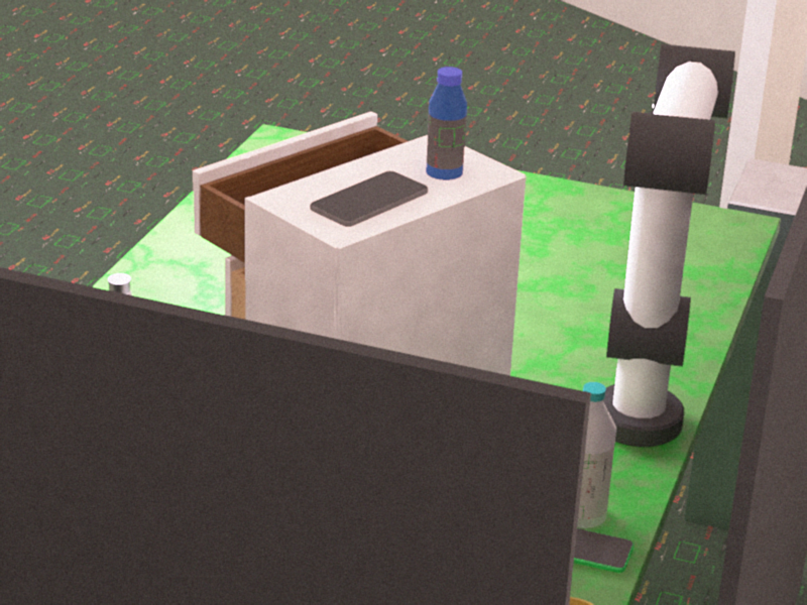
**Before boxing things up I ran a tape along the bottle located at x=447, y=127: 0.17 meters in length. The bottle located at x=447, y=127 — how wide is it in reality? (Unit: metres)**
0.06

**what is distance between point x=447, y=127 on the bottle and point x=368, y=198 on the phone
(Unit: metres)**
0.16

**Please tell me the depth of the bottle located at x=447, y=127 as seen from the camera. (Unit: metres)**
2.79

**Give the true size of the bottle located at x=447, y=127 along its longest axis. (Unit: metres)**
0.17

